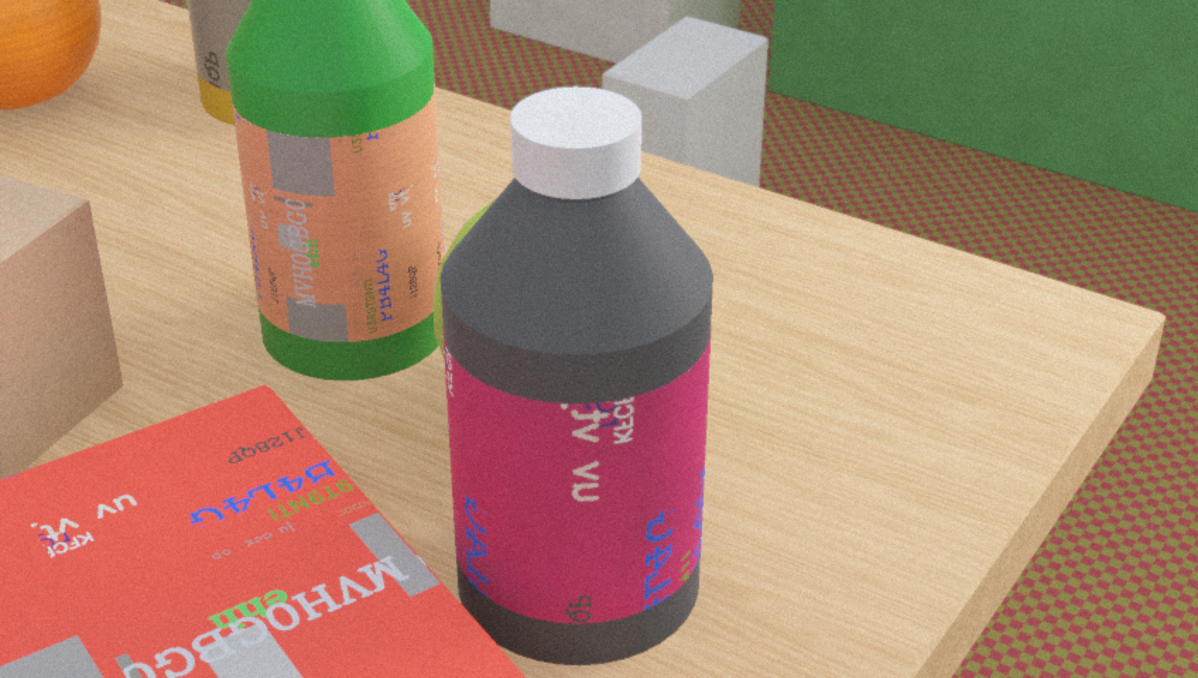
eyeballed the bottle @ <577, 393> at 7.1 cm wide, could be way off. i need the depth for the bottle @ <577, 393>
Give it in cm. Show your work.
True size ≈ 6.4 cm
Edges: (445, 376), (708, 376)
Size in pixels = 708 - 445 = 263 px
Focal length ≈ 1780 px
Distance from the camera = focal length · true size / size in pixels = 1780 · 6.4 / 263 = 43.3 cm
